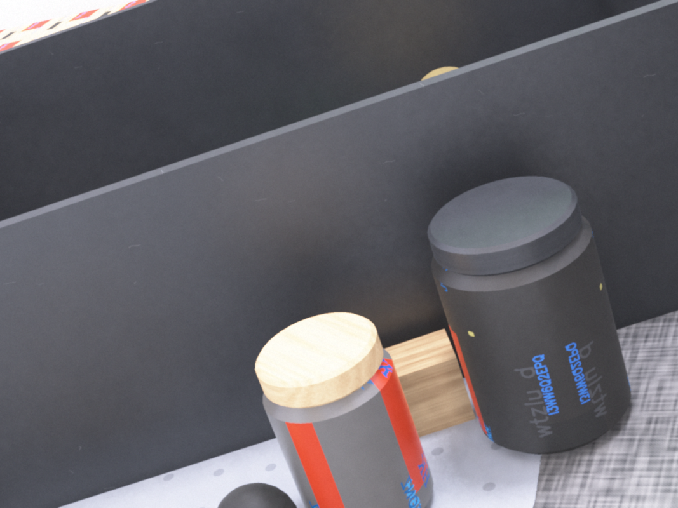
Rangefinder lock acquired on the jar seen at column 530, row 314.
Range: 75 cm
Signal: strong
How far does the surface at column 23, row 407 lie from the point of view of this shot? 88.9 cm.
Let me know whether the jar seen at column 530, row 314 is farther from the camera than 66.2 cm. Yes.
